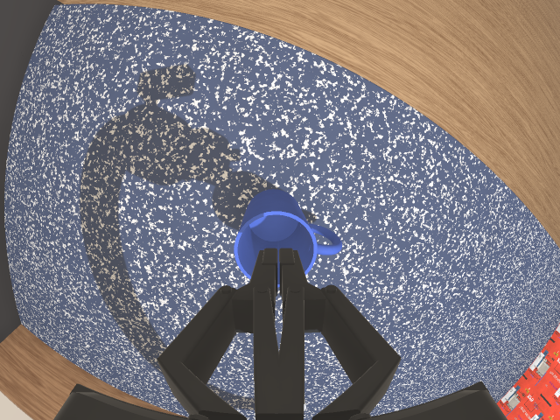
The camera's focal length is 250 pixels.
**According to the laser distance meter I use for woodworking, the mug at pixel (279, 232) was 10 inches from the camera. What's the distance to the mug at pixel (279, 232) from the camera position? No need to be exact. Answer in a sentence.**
I'll go with the given 10 inches.

